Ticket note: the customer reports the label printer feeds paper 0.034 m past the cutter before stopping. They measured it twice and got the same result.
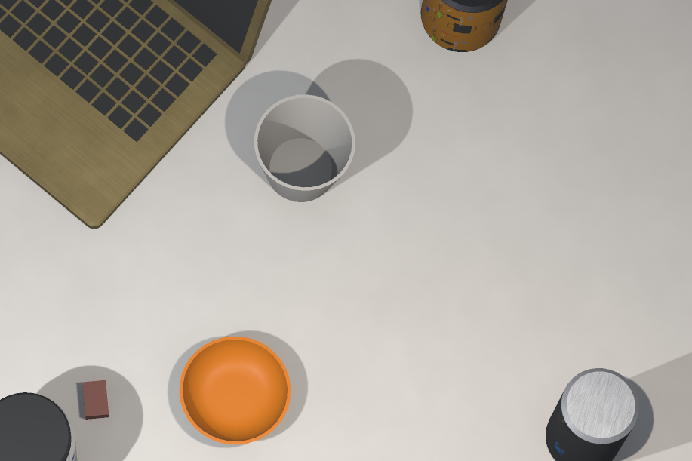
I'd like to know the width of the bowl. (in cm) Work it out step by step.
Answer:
Depth ≈ 286.6 cm
Endpoints: (179, 390), (290, 390)
Size in pixels = 290 − 179 = 111 px
Focal length ≈ 3270 px
Real size = depth × size in pixels / focal length = 286.6 × 111 / 3270 = 9.7 cm
